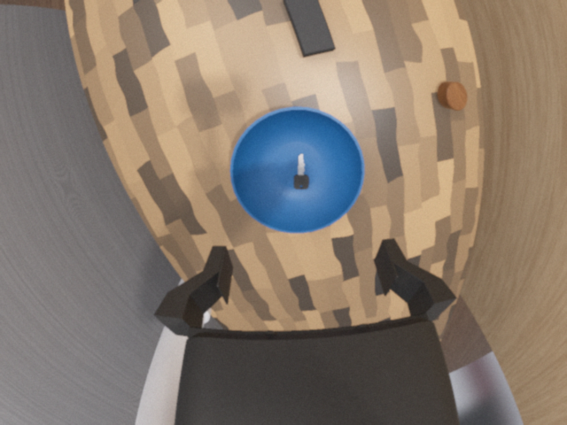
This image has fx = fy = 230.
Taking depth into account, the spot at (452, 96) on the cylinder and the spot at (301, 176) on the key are 23 centimetres apart.
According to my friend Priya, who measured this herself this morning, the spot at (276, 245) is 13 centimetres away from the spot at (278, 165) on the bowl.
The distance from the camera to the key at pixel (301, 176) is 29 centimetres.
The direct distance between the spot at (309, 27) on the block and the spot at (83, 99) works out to 56 centimetres.
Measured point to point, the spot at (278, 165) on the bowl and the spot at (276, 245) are 13 centimetres apart.
